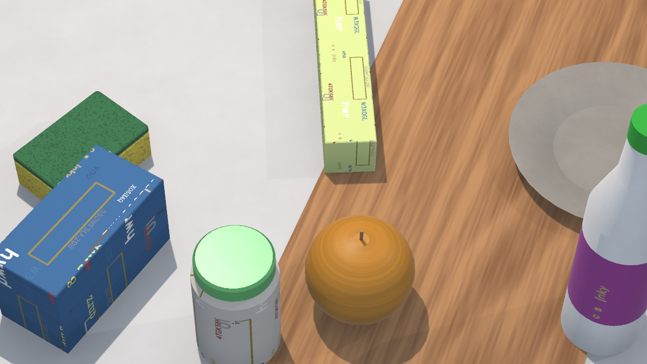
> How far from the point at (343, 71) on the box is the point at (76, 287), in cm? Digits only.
30.5
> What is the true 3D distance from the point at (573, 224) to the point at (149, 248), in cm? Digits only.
33.5
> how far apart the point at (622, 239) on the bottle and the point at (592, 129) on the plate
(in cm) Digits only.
25.7
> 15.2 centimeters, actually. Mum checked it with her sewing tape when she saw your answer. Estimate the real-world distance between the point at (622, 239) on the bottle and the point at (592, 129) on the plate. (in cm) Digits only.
15.2
